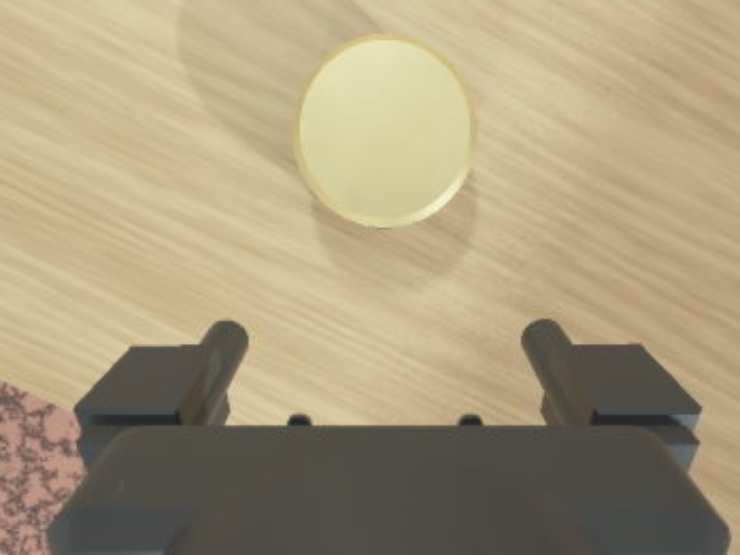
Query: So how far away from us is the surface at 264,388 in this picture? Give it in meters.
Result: 0.256m.
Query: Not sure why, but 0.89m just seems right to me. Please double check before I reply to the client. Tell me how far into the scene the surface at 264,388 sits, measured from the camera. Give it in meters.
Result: 0.256m.
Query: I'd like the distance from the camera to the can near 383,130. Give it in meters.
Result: 0.208m.
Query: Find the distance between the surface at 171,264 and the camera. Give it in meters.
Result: 0.25m.
